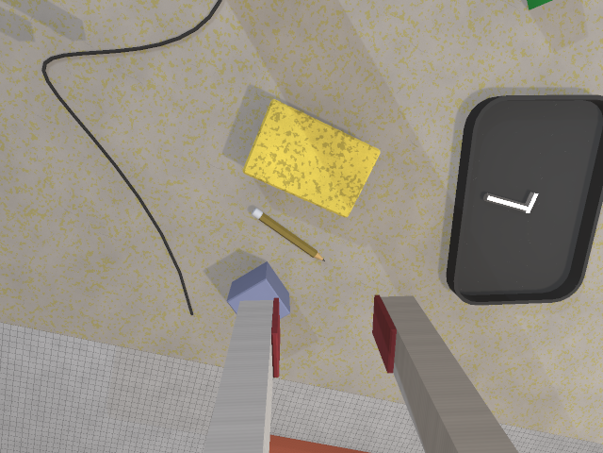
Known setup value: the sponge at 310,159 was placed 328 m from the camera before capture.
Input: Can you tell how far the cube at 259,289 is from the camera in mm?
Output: 351 mm
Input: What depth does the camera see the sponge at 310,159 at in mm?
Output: Roughly 328 mm. The 328 m figure must have the wrong number or unit.
